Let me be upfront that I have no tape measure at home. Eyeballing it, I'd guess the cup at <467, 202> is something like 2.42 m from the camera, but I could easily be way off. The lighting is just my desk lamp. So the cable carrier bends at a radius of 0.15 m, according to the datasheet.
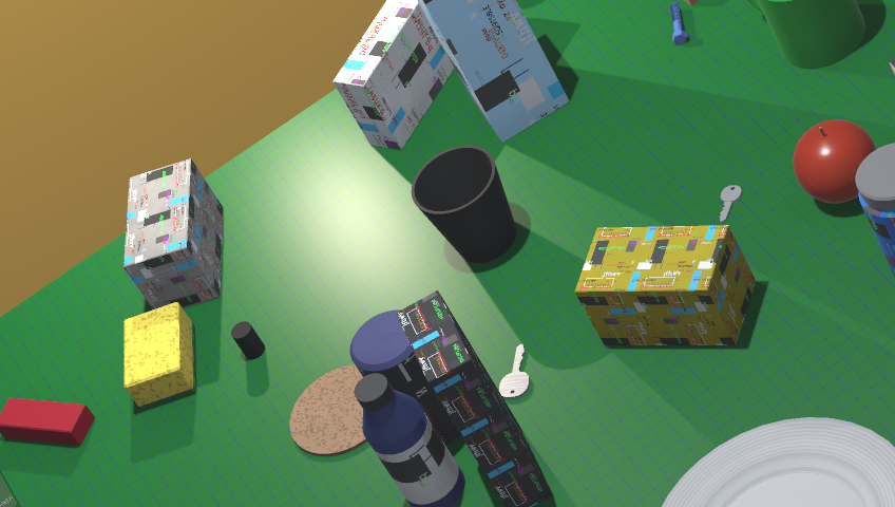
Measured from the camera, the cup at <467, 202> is 2.98 m away.
